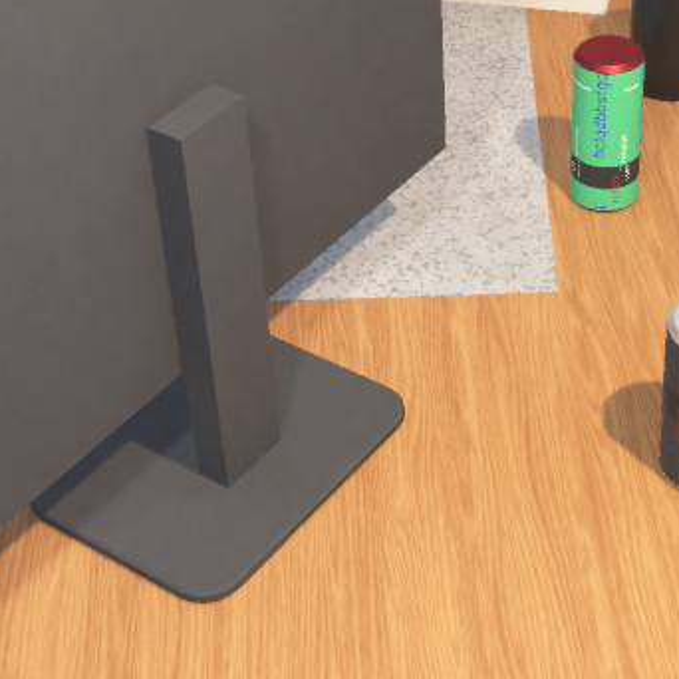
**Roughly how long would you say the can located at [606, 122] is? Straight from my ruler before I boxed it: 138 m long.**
About 138 mm, going by the photo. Is 138 m a typo?

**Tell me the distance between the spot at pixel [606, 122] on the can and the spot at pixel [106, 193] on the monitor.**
around 473 mm

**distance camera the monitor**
around 974 mm

